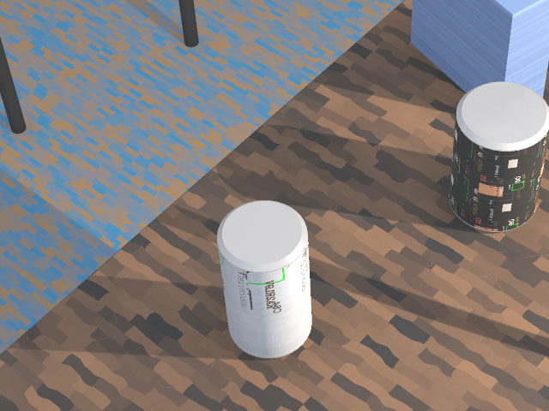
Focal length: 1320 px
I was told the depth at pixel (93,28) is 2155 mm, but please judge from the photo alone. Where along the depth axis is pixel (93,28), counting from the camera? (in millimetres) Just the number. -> 2619
